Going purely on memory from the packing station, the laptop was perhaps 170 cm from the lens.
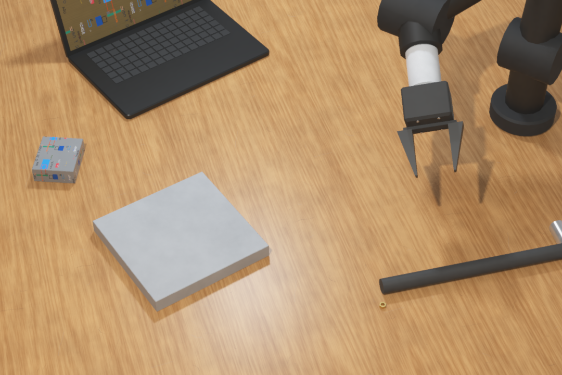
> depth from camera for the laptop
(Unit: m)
about 2.32 m
